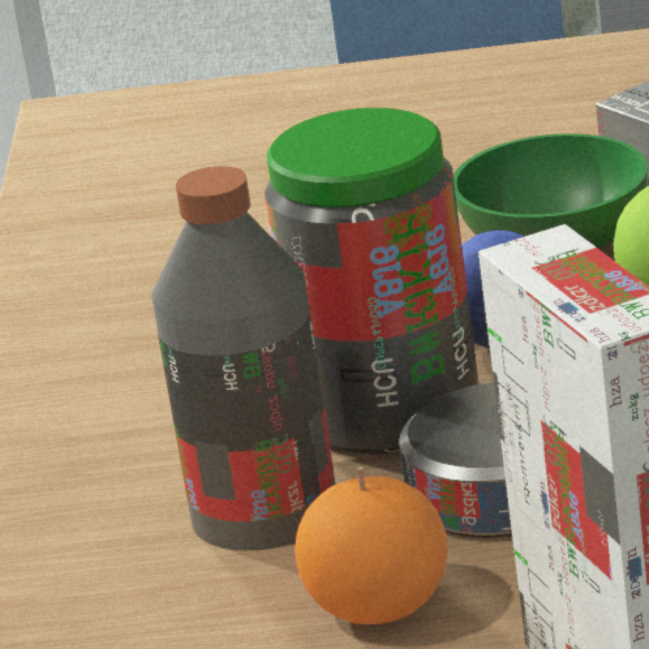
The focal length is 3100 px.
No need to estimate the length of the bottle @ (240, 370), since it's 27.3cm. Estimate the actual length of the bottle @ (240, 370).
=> 27.3cm
